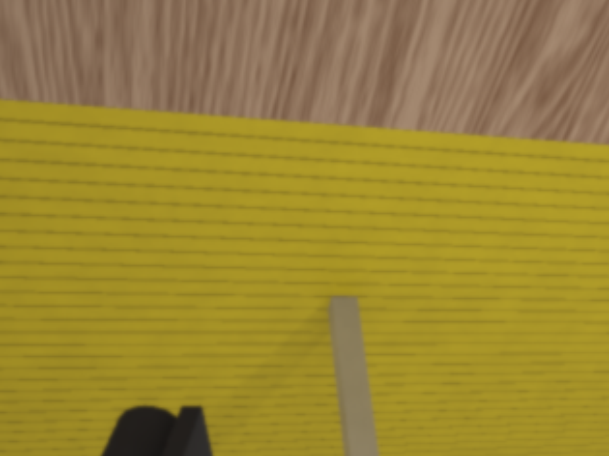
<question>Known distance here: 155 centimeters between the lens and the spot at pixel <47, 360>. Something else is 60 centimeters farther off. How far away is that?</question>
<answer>215 centimeters.</answer>
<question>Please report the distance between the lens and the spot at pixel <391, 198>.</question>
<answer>~132 centimeters.</answer>
